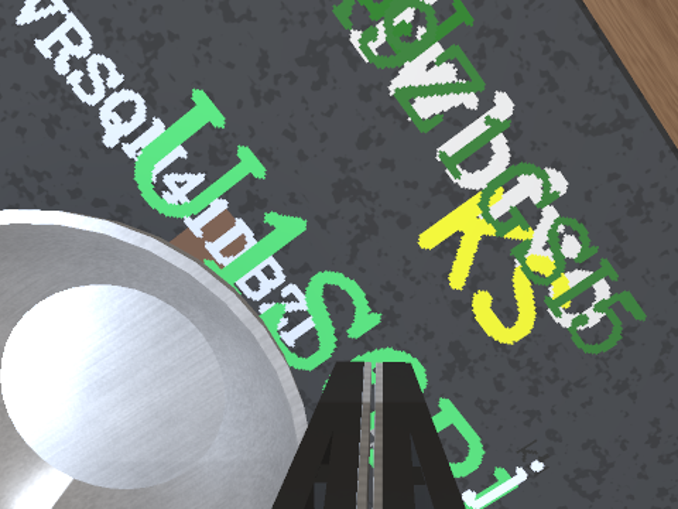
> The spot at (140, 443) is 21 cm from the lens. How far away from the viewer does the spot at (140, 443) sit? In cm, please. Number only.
21
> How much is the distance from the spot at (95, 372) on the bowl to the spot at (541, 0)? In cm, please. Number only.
16
